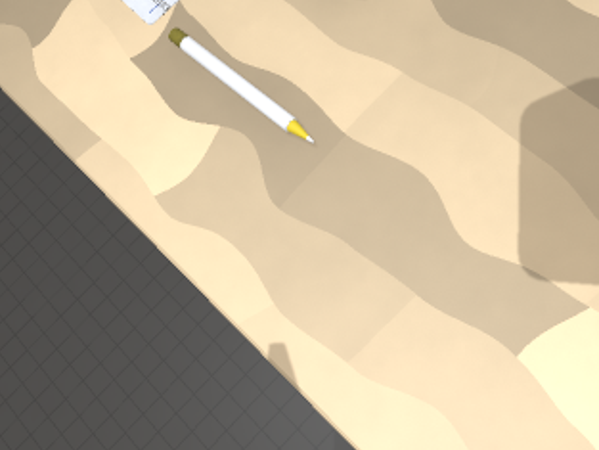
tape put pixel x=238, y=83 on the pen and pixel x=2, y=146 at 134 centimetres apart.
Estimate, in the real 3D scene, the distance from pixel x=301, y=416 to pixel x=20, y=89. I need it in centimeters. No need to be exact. 88
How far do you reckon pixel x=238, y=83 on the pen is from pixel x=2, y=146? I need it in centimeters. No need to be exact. 134
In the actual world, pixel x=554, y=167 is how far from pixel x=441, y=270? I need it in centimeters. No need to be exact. 9
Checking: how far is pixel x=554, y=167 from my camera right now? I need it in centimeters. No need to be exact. 43
